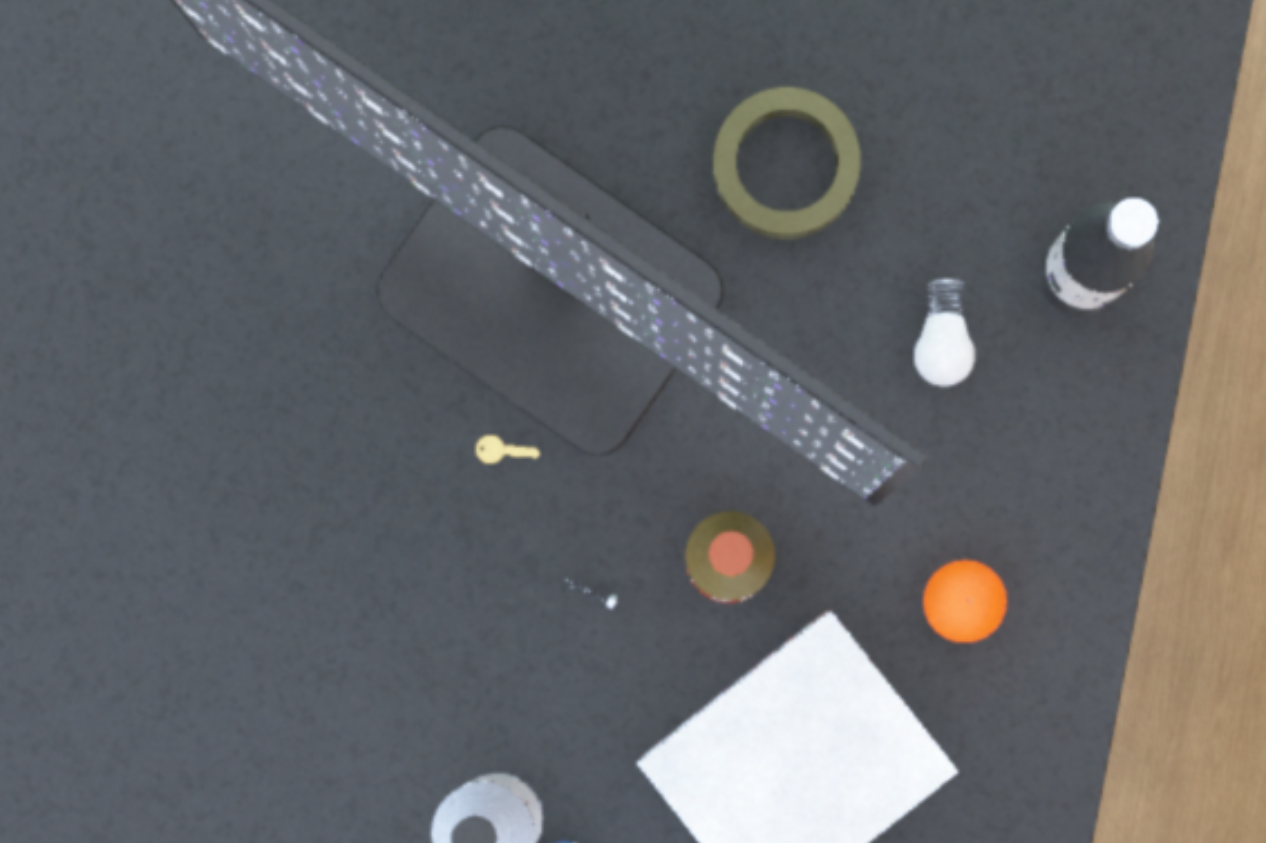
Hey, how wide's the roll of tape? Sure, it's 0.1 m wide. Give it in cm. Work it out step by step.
Actual size = 10.0 cm (as stated)
Answer: 10.0 cm
